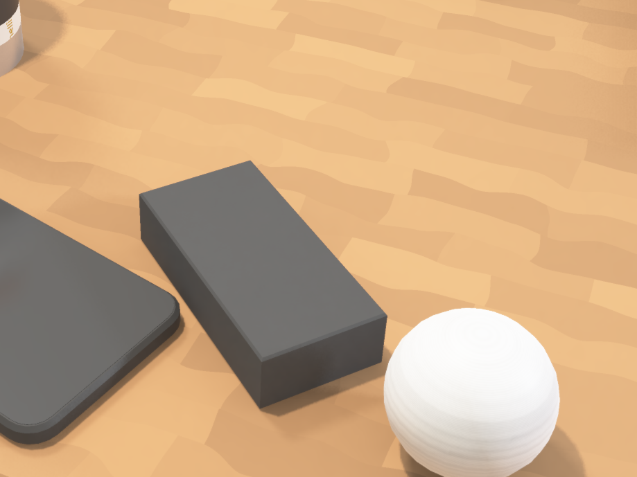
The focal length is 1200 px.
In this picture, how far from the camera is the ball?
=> approximately 0.321 meters
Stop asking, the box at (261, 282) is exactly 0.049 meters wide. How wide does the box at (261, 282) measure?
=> 0.049 meters
